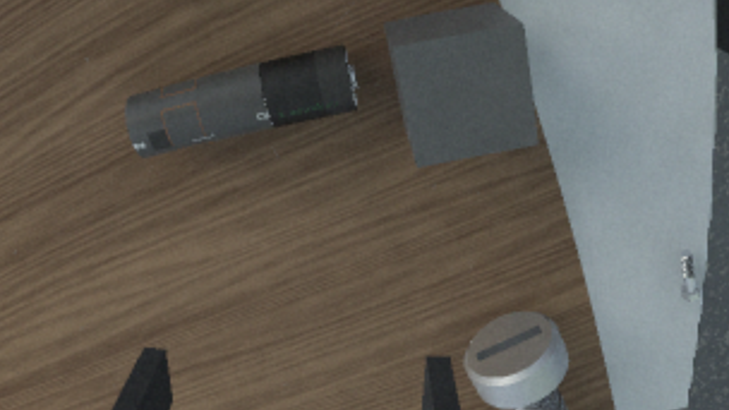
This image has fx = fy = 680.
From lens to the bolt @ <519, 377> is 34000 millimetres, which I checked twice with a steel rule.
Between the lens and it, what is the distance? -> It looks closer to 229 millimetres, so I'd double-check that 34000 millimetres.
